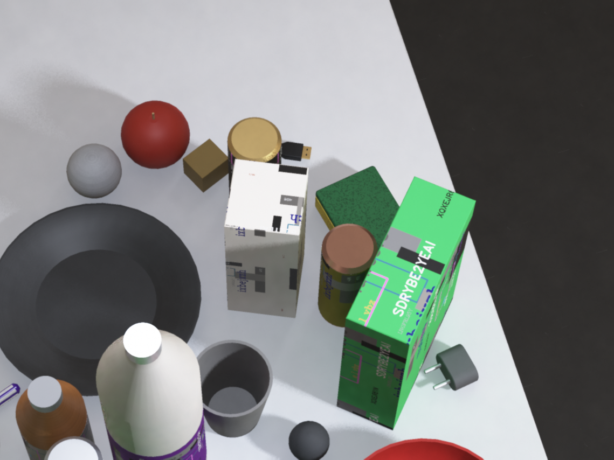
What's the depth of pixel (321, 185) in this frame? Seen from the camera, pixel (321, 185) lies at a depth of 1.82 meters.
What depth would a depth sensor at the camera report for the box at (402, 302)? Seen from the camera, the box at (402, 302) lies at a depth of 1.52 meters.
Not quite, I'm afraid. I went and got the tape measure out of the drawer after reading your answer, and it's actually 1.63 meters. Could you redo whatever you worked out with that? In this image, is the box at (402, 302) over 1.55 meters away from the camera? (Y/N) Y
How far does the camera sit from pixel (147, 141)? The depth of pixel (147, 141) is 1.89 meters.
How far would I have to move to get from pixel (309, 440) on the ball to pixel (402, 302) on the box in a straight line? As the crow flies, pixel (309, 440) on the ball to pixel (402, 302) on the box is 0.22 meters.
